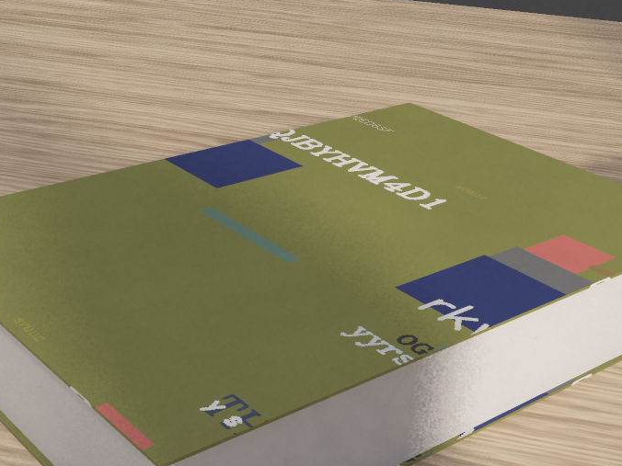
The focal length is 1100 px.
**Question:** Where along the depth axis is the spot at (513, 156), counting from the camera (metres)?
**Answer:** The camera is 0.42 m from the spot at (513, 156).

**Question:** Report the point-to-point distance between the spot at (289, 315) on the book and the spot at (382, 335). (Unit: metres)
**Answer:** Approximately 0.03 m.

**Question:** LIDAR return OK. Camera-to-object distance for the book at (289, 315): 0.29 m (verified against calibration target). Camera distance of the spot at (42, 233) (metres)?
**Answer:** It's 0.33 m away.

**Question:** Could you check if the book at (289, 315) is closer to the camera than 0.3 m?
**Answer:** yes

